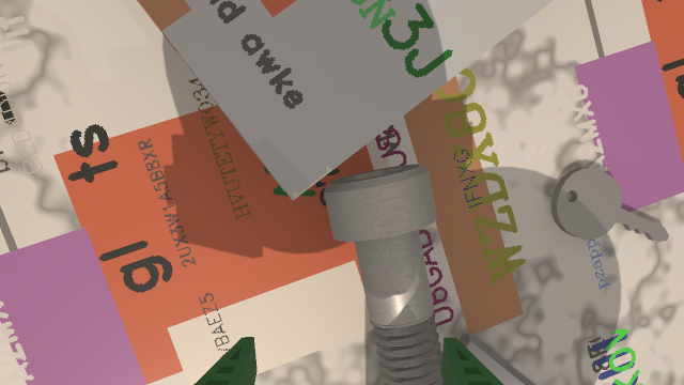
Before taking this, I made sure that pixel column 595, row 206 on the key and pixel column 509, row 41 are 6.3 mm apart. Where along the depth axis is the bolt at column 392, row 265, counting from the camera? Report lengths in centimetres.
Close to 15.1 cm.
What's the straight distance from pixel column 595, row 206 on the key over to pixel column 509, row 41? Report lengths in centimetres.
6.3 mm can't be right. It looks like about 6.3 cm.
